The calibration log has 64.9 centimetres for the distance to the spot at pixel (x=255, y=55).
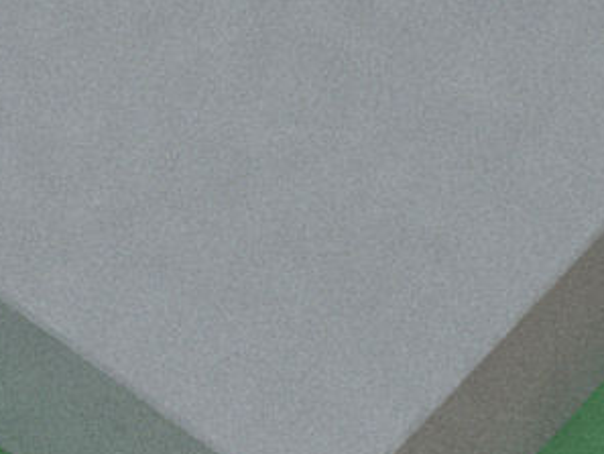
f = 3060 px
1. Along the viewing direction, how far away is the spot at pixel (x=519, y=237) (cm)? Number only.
62
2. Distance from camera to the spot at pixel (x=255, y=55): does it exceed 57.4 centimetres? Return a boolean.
True
